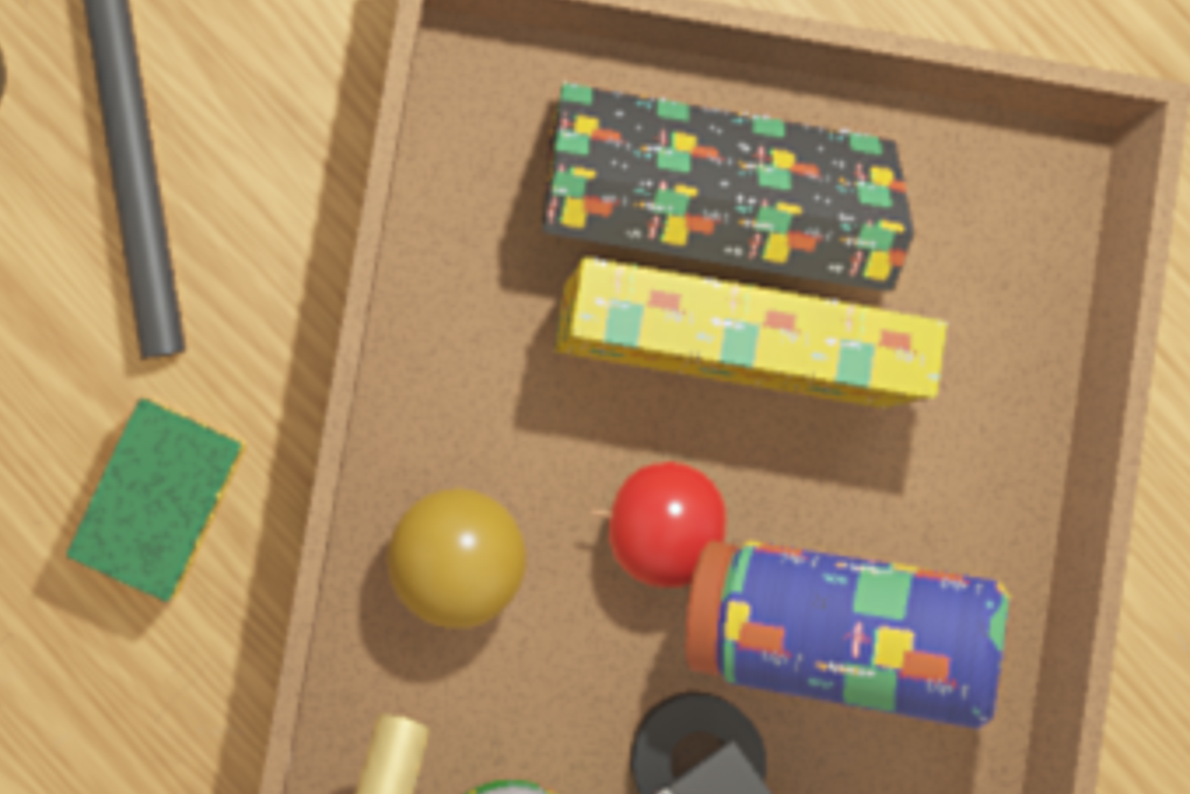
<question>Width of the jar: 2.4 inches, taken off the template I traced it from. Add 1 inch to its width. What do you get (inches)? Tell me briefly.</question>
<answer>It works out to 3.4 inches.</answer>
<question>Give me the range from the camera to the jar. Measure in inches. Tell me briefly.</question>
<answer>The camera is 31.8 inches from the jar.</answer>
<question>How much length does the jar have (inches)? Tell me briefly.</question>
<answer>5.1 inches.</answer>
